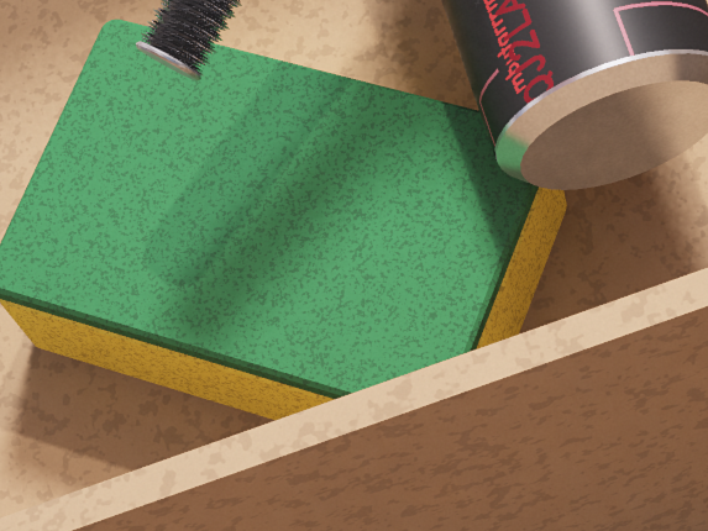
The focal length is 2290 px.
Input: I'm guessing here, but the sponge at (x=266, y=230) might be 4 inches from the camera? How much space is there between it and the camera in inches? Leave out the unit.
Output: 20.2
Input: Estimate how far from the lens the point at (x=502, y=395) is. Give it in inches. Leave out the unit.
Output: 16
